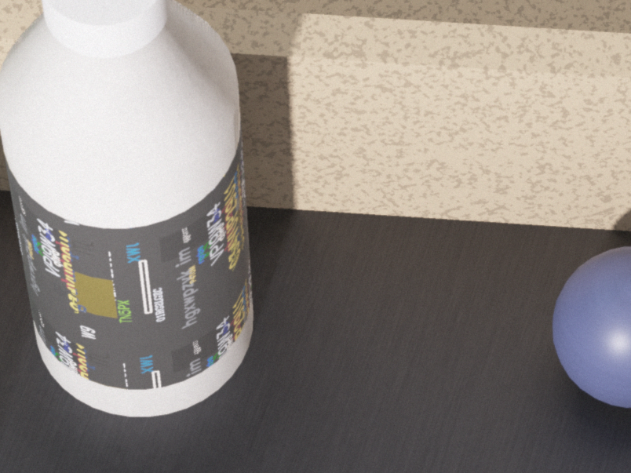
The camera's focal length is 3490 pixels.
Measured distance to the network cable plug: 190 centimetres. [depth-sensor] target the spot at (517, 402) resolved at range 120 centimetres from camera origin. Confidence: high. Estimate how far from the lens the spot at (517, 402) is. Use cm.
120 cm
